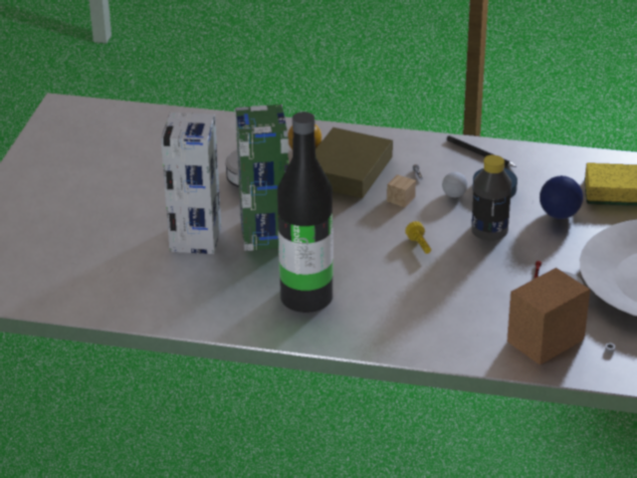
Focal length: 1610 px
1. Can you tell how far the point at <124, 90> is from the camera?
Roughly 4.39 m
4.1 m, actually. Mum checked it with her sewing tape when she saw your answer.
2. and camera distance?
4.1 m
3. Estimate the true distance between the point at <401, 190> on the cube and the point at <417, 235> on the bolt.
Roughly 0.1 m
